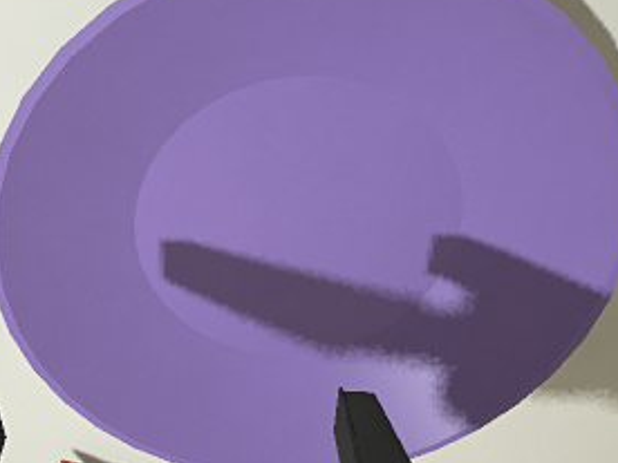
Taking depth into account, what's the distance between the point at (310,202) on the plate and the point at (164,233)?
I get 44 mm.

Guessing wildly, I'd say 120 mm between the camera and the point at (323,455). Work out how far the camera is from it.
The point at (323,455) sits about 224 mm away.

